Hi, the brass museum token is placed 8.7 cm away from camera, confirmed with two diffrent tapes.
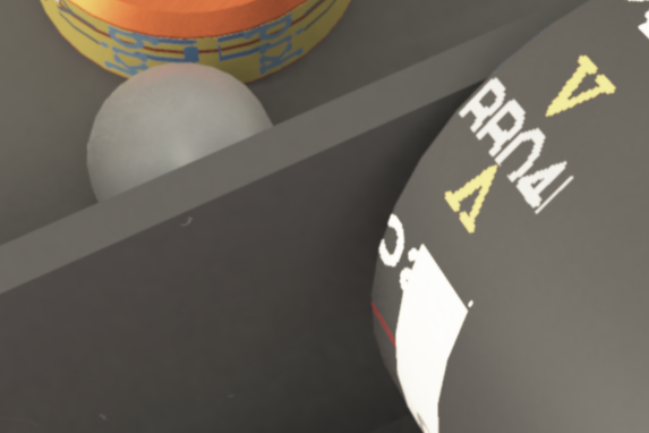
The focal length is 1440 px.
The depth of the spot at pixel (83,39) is 34.4 cm.
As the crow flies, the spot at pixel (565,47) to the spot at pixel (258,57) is 19 cm.
